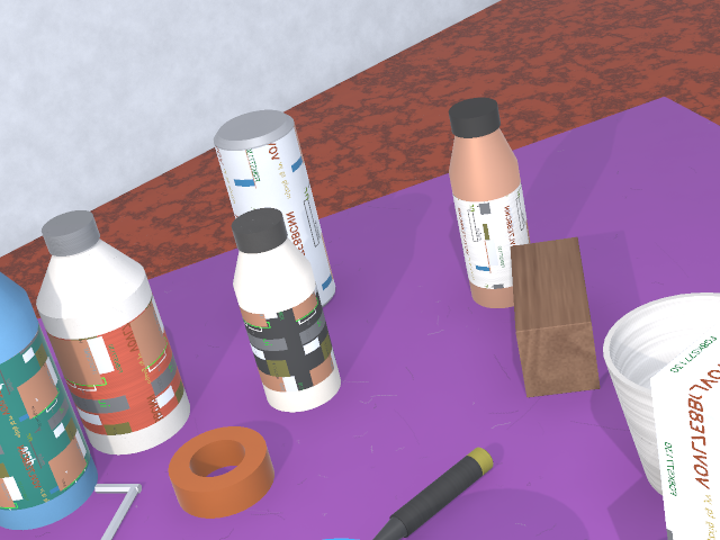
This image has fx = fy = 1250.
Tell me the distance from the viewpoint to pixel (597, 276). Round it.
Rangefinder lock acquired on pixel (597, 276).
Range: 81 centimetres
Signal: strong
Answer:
81 centimetres
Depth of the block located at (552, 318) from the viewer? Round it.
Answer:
69 centimetres
